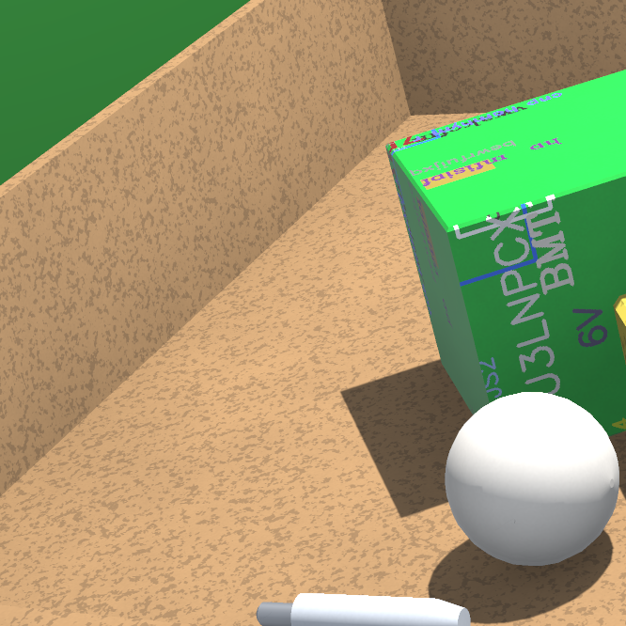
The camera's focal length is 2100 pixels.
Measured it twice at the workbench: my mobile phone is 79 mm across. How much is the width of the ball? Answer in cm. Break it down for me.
Depth ~ 47.2 cm
Opposite edges: (445, 478), (618, 478)
Span in the image = 618 - 445 = 173 px
Physical span = depth * span in the image / focal length = 47.2 * 173 / 2100 = 3.9 cm
